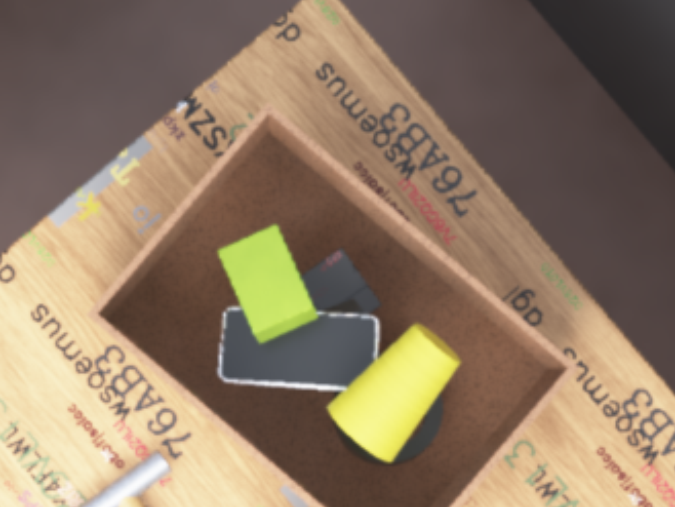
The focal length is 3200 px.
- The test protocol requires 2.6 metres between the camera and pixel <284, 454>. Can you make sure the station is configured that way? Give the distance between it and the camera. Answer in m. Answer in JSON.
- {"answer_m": 3.19}
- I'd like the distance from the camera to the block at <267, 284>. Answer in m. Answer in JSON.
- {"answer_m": 3.01}
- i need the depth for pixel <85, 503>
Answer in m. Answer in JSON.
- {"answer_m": 3.16}
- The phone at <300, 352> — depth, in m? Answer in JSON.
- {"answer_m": 3.04}
